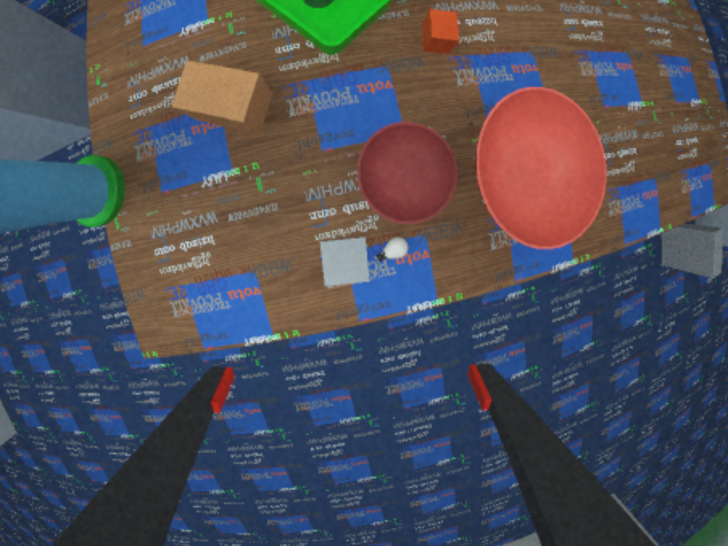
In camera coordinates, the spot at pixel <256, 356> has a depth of 1087 mm.
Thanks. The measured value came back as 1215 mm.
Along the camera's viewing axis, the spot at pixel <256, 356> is 1215 mm out.
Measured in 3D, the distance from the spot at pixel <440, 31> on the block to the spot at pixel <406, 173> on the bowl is 181 mm.
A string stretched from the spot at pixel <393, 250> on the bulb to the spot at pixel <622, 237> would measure 386 mm.
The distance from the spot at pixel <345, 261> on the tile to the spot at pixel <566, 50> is 454 mm.
